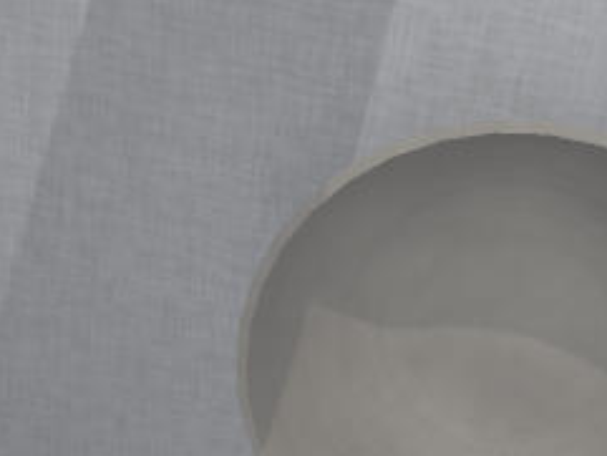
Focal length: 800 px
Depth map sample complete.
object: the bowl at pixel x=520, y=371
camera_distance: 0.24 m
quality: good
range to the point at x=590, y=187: 0.2 m
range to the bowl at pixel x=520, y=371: 0.24 m
